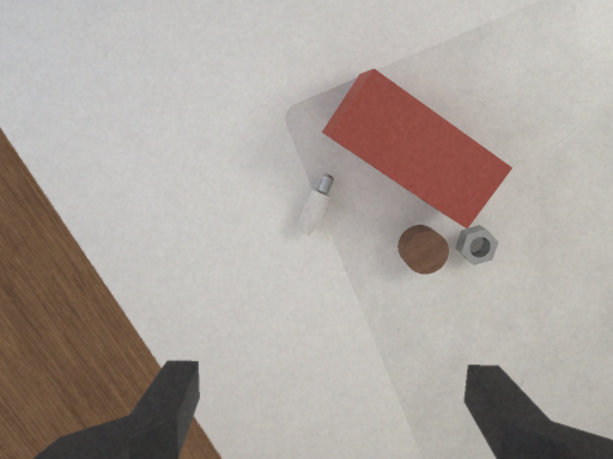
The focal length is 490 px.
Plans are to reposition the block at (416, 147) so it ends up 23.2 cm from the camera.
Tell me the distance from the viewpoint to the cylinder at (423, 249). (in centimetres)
36.4 cm

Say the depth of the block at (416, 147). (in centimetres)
31.5 cm

